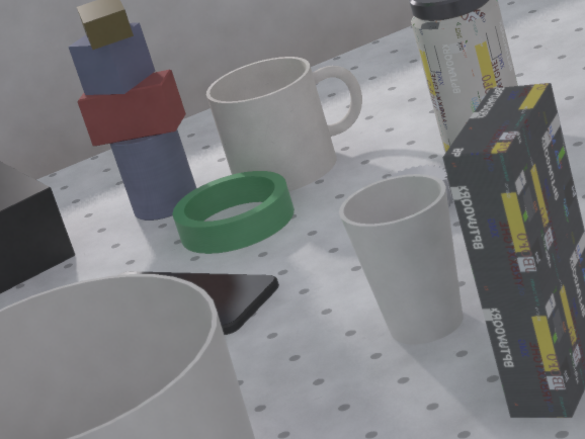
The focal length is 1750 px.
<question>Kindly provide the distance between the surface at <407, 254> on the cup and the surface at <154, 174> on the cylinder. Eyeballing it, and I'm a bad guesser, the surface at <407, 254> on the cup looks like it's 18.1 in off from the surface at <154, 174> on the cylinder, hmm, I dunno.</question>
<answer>around 15 in</answer>
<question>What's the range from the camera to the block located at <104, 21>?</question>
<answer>around 54.7 in</answer>
